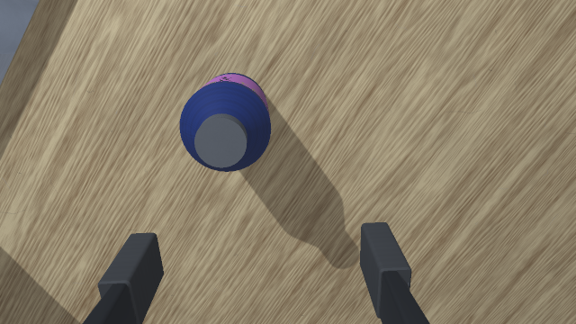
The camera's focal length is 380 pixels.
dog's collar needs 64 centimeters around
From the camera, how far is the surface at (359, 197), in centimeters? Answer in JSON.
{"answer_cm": 37.7}

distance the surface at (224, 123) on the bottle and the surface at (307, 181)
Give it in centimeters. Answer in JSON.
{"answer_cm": 16.5}

